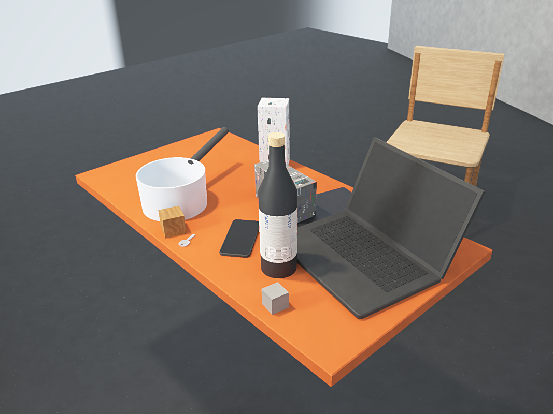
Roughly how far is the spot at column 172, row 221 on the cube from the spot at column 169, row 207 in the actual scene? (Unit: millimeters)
Around 51 mm
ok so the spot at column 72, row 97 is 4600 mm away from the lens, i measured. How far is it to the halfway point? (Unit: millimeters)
2300 mm
